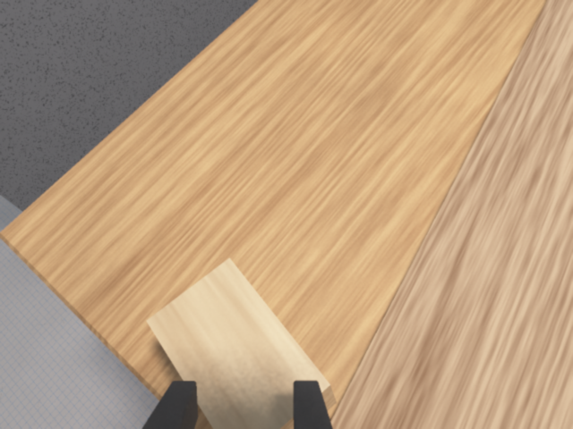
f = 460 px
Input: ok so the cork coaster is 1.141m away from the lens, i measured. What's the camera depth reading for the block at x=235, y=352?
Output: Around 0.13m
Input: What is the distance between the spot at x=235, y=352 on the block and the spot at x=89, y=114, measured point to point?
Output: Around 0.555m
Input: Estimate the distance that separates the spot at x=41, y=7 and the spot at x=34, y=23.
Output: Around 0.019m
